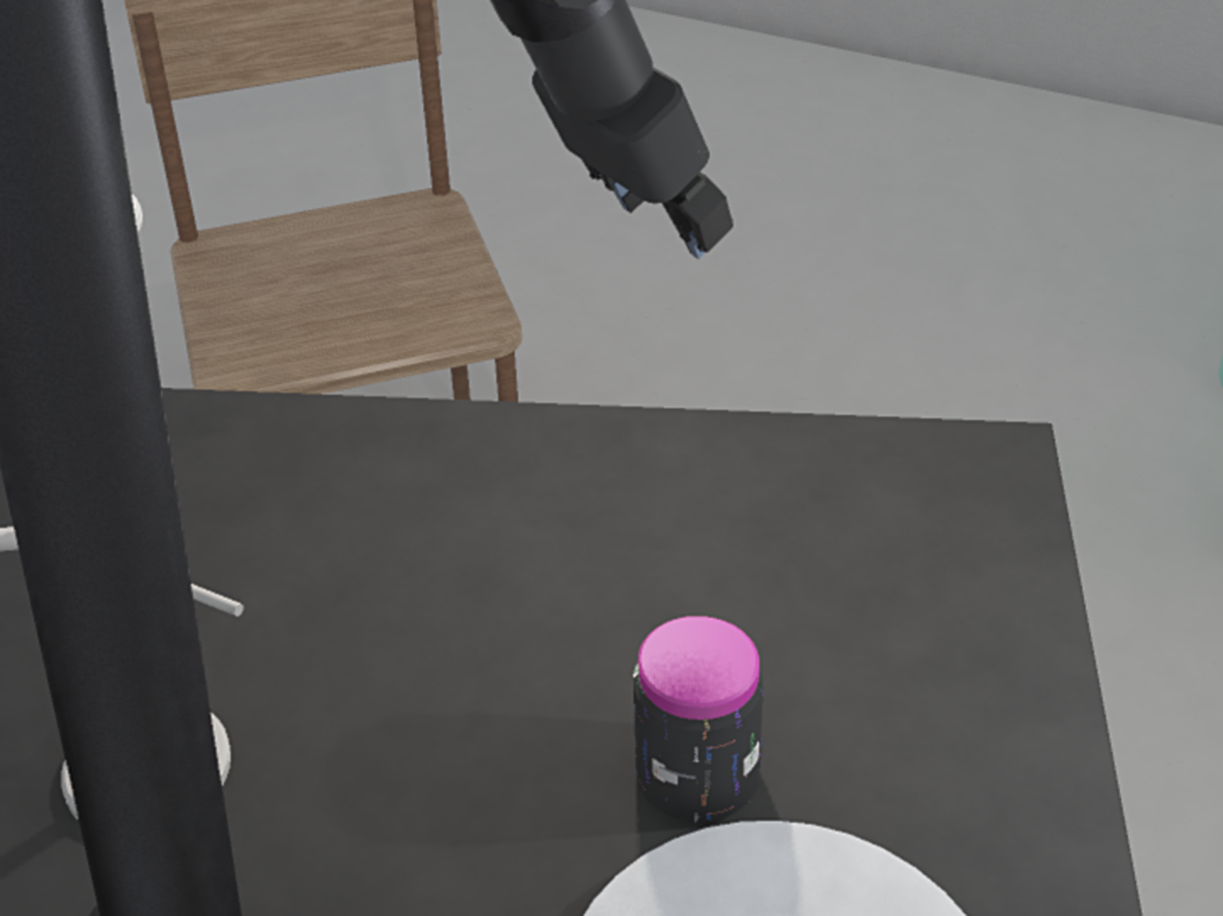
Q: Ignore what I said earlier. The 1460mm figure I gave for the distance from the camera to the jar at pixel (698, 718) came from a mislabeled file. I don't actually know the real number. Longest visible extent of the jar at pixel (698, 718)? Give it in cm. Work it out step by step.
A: Distance from the camera ≈ 108.9 cm
Opposite edges: (698, 617), (698, 820)
Apparent size = 820 - 617 = 203 px
Focal length ≈ 1690 px
Physical size = distance from the camera * apparent size / focal length = 108.9 * 203 / 1690 = 13.1 cm
